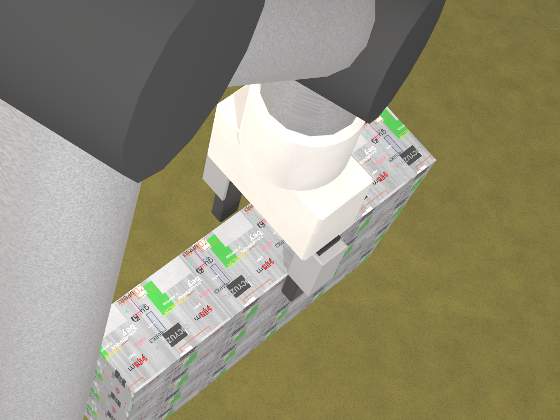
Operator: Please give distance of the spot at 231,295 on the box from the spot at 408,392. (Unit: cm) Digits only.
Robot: 153.4
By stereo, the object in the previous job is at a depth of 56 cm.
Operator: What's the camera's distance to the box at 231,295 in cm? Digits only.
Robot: 77.8
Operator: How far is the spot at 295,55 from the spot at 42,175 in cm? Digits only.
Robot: 13.2
